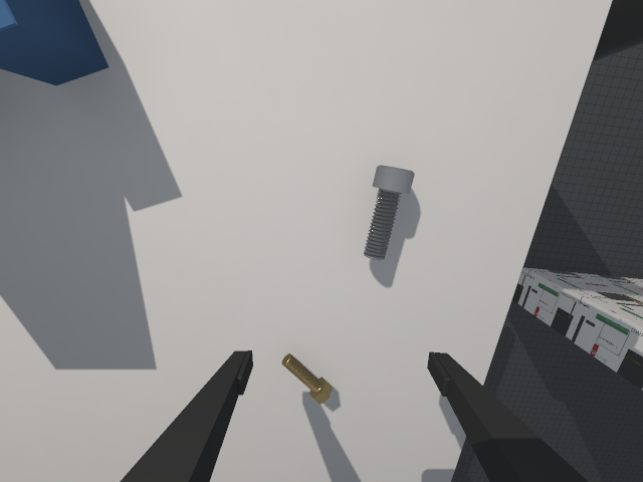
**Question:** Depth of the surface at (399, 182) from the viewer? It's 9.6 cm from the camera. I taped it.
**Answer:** From what you told me, 9.6 cm.

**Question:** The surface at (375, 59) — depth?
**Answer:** 9.8 cm from the camera.

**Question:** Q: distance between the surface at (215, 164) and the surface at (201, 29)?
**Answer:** 4.6 cm

